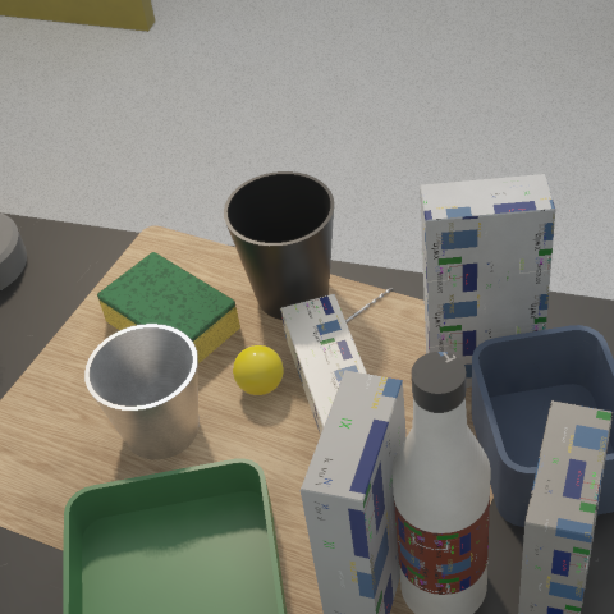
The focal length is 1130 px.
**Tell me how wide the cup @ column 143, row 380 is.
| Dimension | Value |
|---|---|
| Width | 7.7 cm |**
7.7 cm

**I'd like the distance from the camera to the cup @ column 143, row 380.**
88.6 cm

